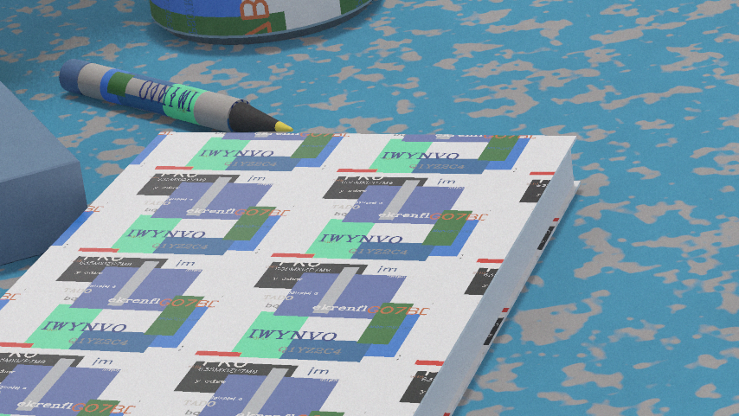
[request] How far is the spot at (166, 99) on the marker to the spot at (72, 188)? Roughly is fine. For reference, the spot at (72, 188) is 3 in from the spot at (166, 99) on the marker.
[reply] 3 in
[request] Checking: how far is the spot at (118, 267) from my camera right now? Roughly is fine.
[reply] approx. 21 in
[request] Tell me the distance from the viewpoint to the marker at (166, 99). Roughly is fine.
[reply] approx. 26 in
